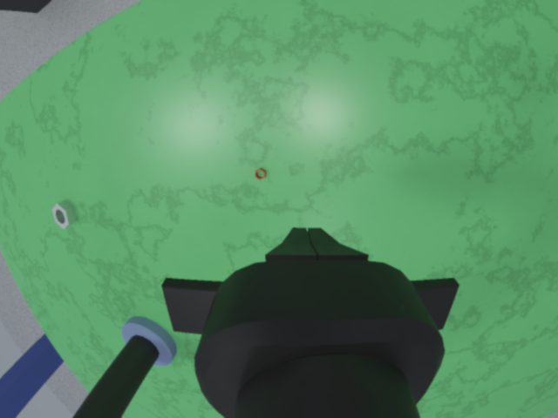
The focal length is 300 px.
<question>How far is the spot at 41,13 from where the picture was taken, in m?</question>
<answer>1.066</answer>
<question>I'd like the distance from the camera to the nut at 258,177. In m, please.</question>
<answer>0.267</answer>
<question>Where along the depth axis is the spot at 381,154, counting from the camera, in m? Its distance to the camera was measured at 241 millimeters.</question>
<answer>0.241</answer>
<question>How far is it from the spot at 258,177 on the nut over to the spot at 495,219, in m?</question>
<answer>0.234</answer>
